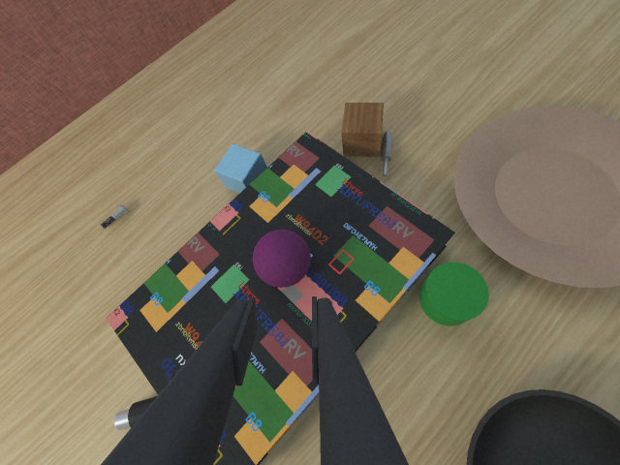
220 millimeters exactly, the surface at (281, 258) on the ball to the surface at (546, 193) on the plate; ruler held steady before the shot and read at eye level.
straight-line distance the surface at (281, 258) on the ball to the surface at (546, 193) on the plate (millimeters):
220
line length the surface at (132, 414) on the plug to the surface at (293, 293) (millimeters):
140
